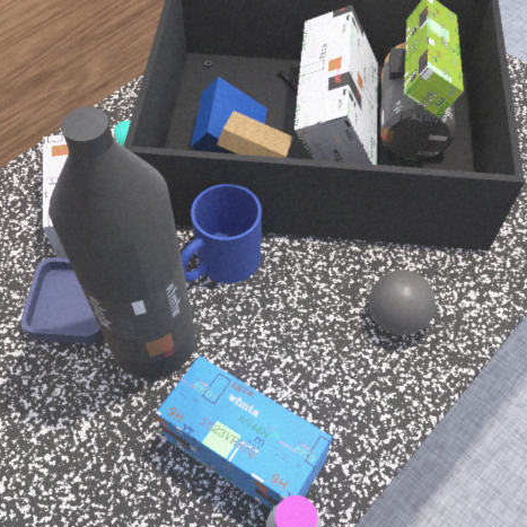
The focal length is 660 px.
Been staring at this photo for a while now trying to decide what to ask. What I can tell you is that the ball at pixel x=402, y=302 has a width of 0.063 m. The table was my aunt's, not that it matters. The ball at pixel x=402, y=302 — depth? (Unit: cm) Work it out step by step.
Real span = 6.3 cm (your figure)
Opposite edges: (369, 302), (435, 302)
Apparent span = 435 − 369 = 66 px
Depth = focal length × real span / apparent span = 660 × 6.3 / 66 = 63.0 cm
